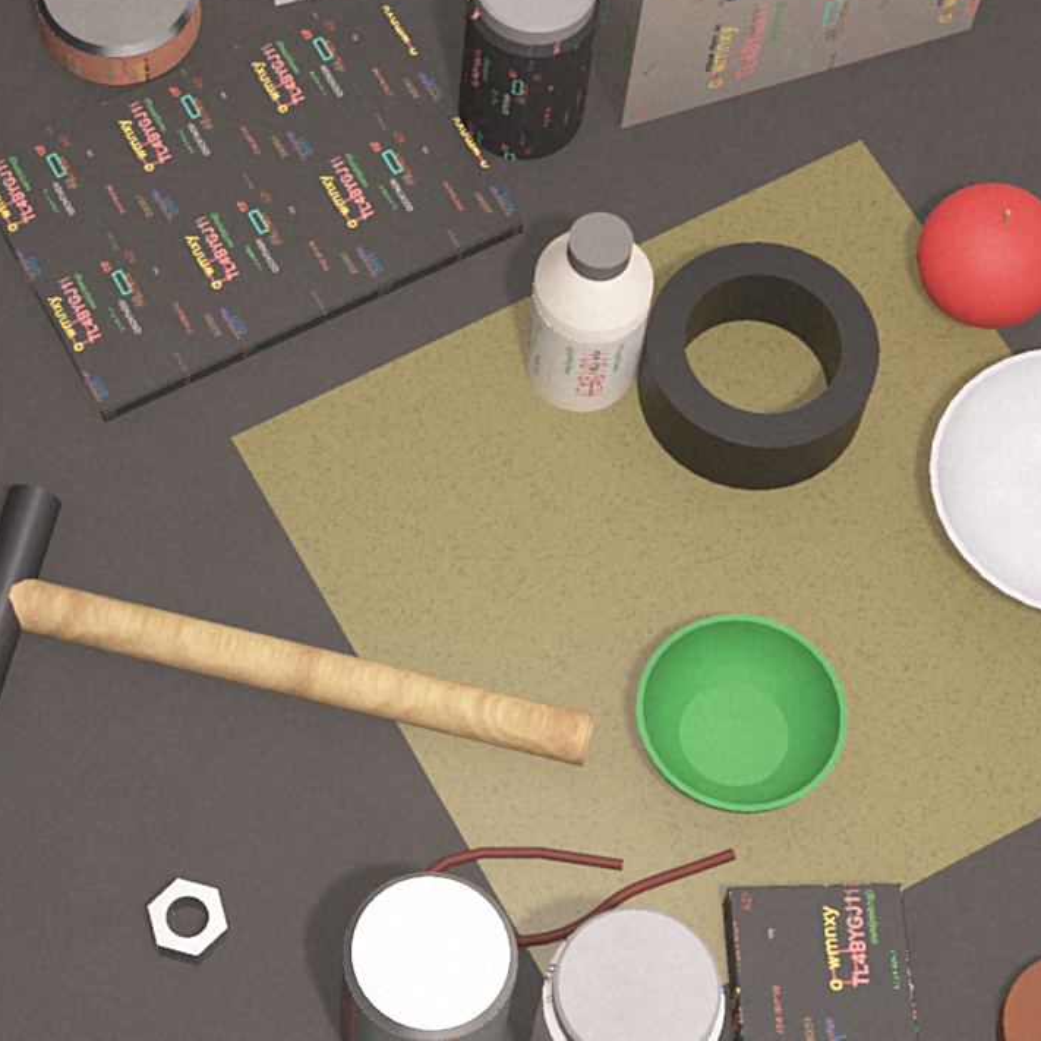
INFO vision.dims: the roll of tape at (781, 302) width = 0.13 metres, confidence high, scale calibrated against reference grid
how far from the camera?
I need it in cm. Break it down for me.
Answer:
Real span ≈ 13.0 cm, as given
Opposite edges: (645, 338), (868, 394)
Span in the image = √((868 - 645)² + (394 - 338)²) = 230 px
Focal length ≈ 3290 px
Distance = focal length × real span / span in the image = 3290 × 13.0 / 230 = 186.0 cm
